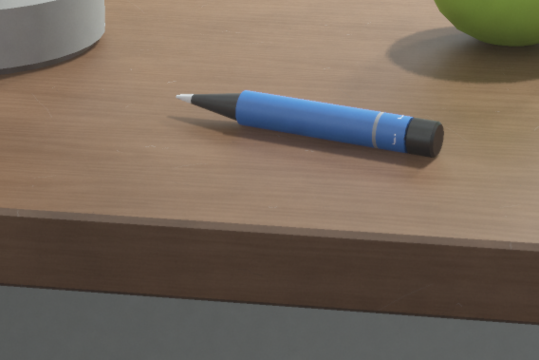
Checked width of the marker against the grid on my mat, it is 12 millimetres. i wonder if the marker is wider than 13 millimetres no
